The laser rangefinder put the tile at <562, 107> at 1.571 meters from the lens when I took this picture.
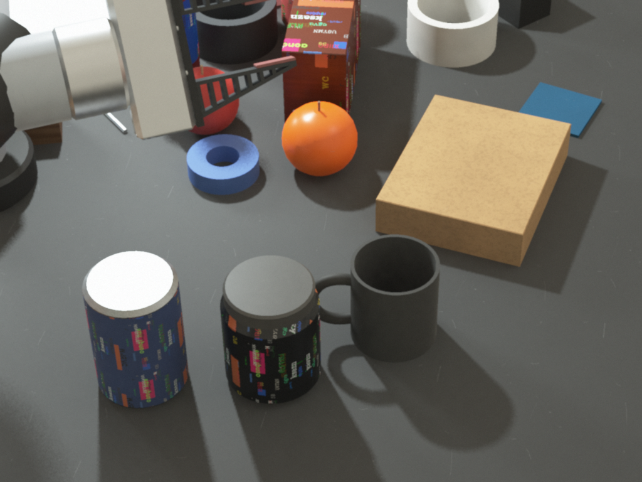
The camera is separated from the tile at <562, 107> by 1.571 meters.
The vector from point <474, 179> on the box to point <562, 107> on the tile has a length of 0.207 meters.
